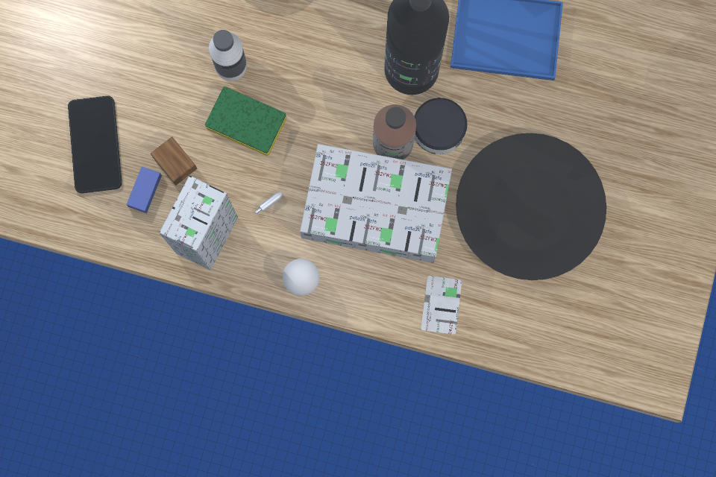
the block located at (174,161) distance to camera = 1.98 metres.
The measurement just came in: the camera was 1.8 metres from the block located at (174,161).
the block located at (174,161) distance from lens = 1.8 metres.
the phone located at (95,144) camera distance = 1.82 metres.
